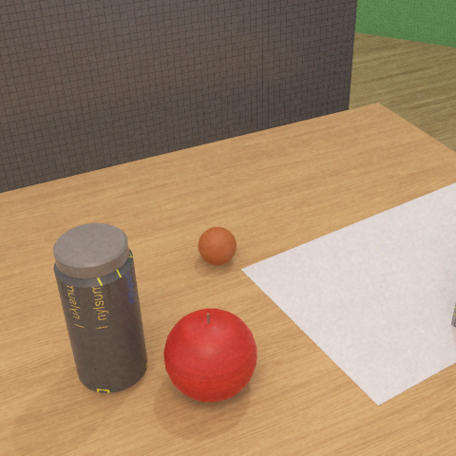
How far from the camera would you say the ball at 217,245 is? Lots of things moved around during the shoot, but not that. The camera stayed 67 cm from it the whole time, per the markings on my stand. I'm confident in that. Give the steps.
Distance from the camera = 67.0 cm (as stated)
So the depth is 67.0 cm.
